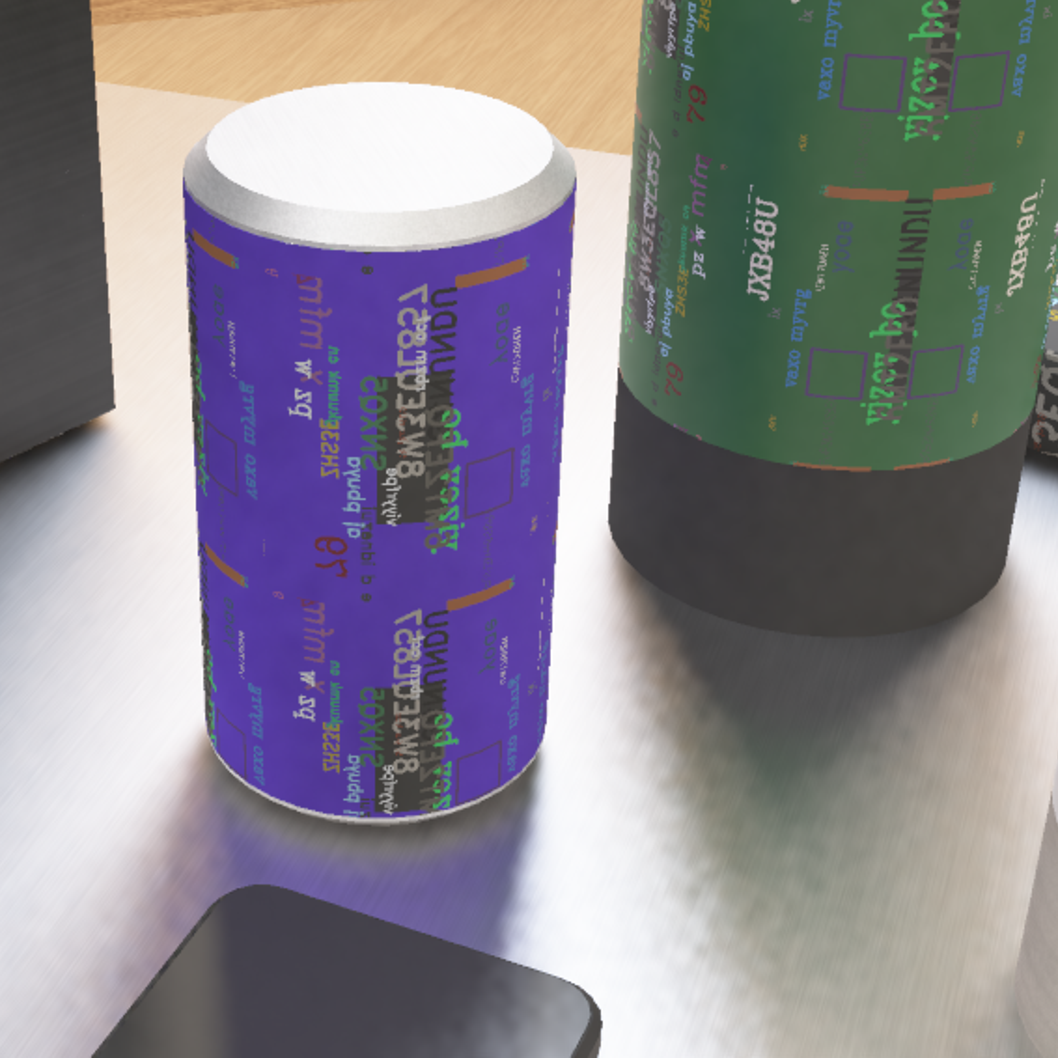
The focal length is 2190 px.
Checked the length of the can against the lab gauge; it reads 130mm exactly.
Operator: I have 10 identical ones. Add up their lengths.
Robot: 1300mm
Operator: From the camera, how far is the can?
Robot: 350mm
